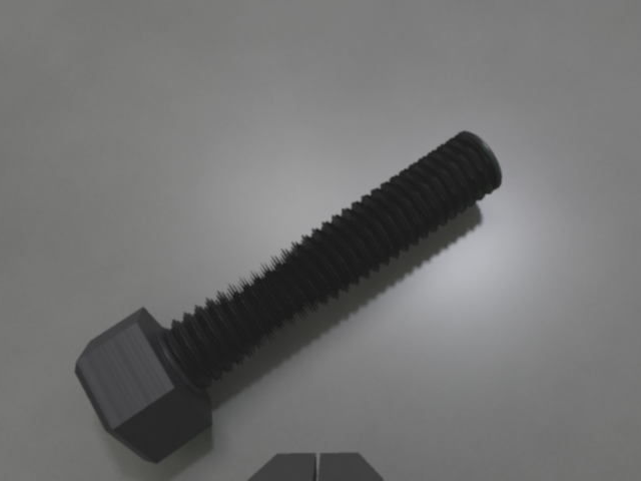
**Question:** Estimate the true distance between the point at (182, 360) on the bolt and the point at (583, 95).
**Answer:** Measured in 3D, the distance from the point at (182, 360) on the bolt to the point at (583, 95) is 118 mm.

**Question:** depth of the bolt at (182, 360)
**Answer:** The camera is separated from the bolt at (182, 360) by 112 mm.

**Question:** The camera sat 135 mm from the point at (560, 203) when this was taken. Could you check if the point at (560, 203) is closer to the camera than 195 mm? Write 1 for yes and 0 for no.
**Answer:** 1

